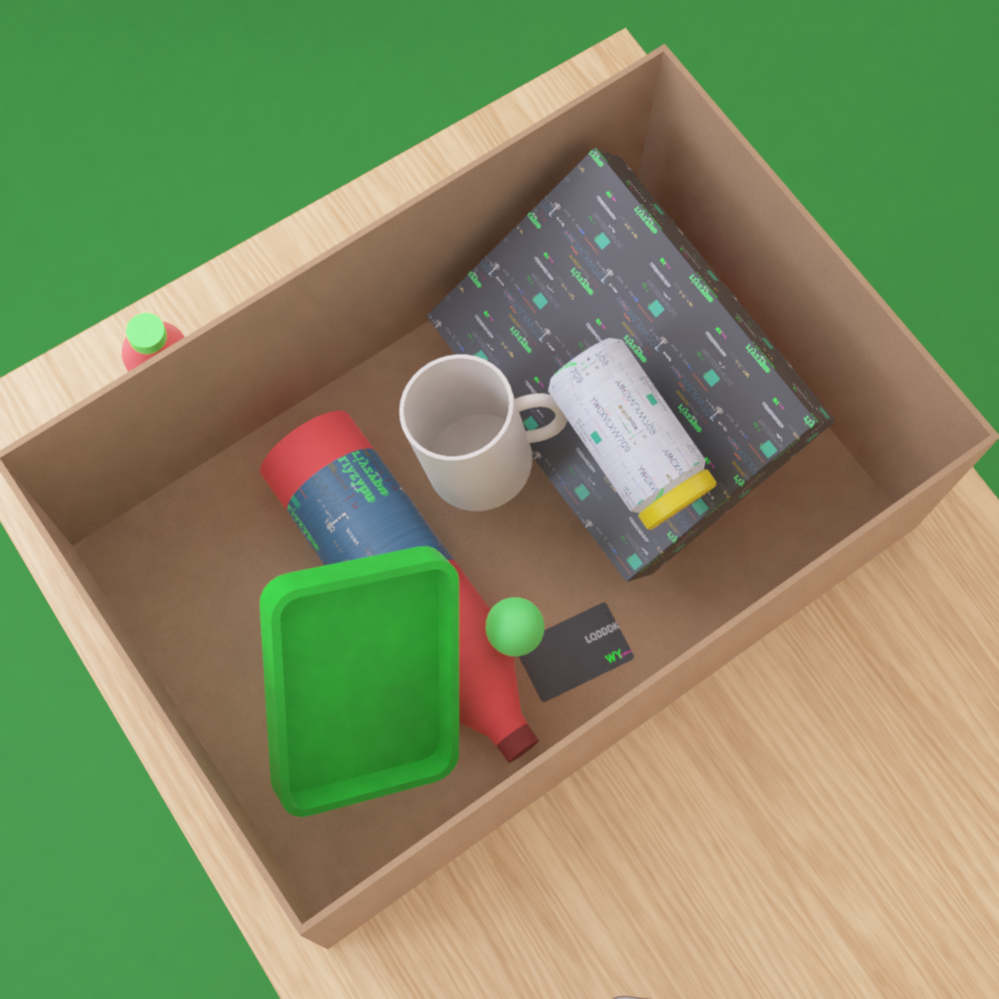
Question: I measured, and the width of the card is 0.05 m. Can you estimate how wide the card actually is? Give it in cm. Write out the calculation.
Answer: Actual size = 5.0 cm (given)
Answer: 5.0 cm
